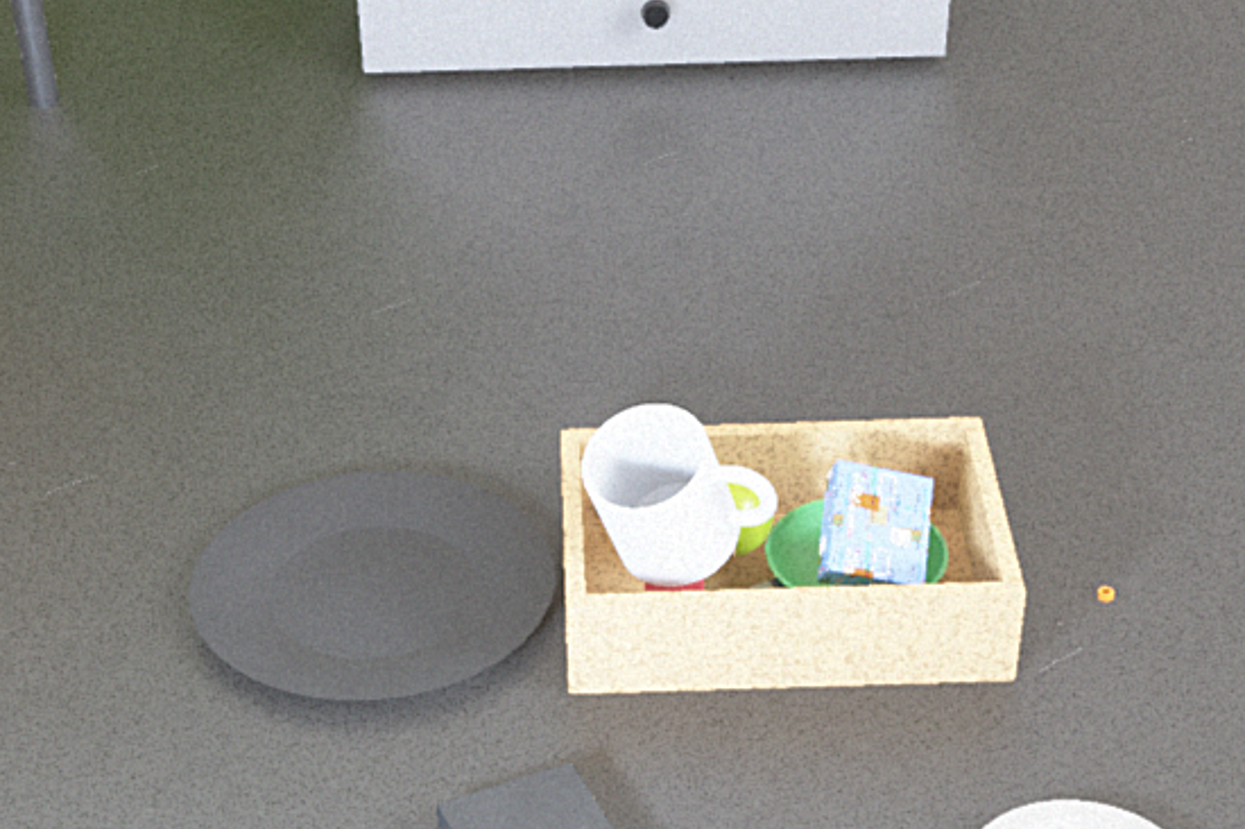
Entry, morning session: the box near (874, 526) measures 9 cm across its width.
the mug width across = 15 cm
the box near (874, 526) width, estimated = 9 cm
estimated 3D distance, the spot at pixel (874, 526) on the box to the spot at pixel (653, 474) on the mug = 19 cm
